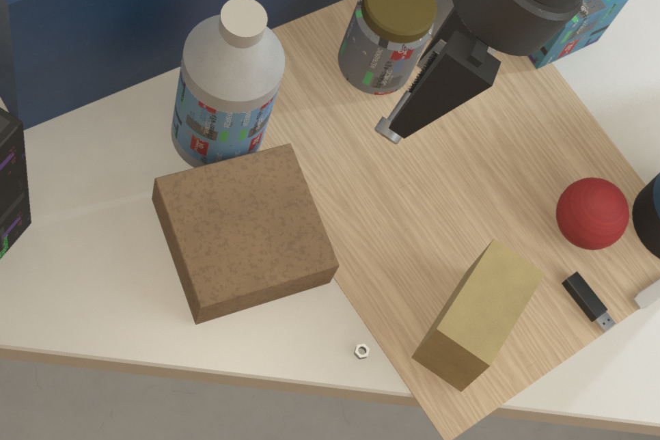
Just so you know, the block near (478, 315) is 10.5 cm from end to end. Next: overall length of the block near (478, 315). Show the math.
Physical size = 10.5 cm, as given
So the length is 10.5 cm.
